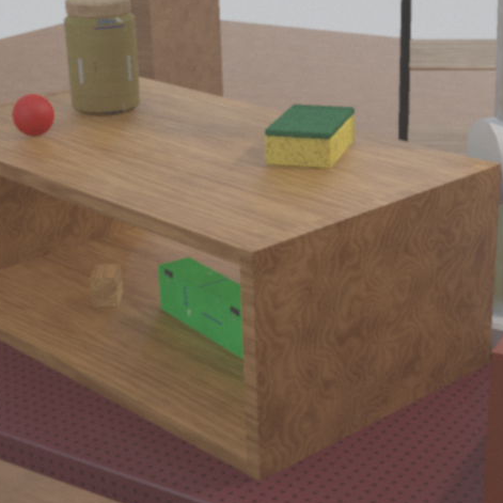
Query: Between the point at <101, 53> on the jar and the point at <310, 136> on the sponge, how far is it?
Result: About 28 cm
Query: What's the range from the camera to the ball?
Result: About 115 cm
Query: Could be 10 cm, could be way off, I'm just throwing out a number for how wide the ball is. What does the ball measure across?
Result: About 4 cm
